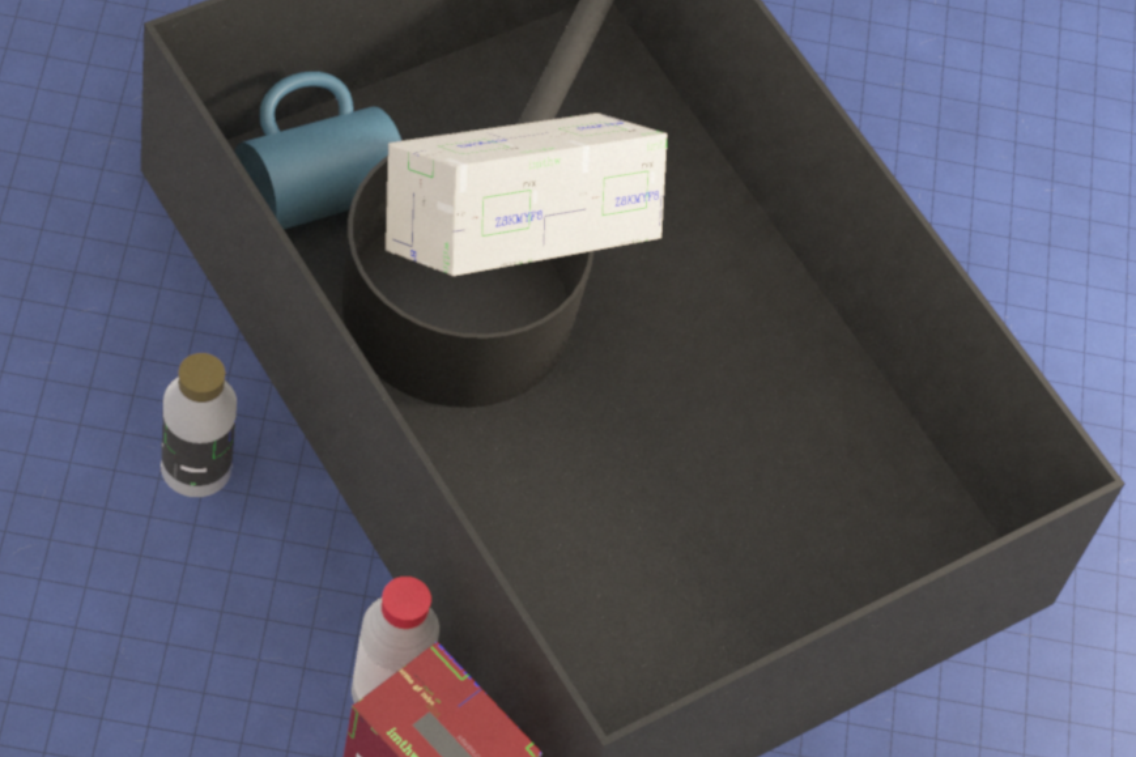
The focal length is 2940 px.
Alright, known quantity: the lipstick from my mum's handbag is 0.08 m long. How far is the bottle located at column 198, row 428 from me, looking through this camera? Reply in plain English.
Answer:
Estimated at 1.92 m.
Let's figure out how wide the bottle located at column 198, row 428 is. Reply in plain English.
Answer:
Something like 0.05 m.
